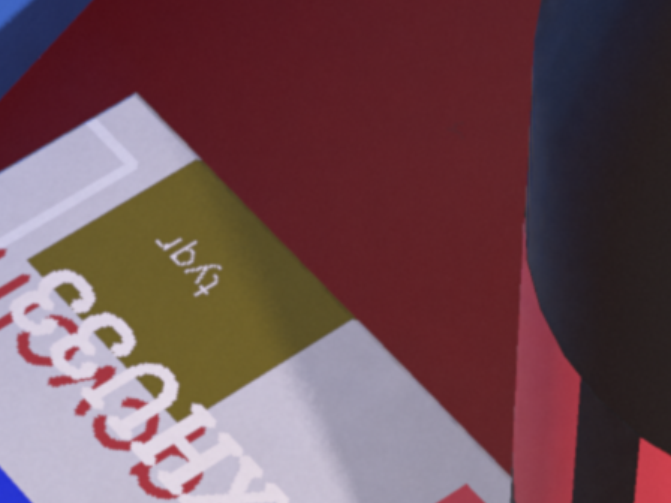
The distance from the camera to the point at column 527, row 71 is 524 mm.
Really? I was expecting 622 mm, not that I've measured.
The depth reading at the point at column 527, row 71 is 524 mm.
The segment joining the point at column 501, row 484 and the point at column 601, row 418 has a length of 106 mm.
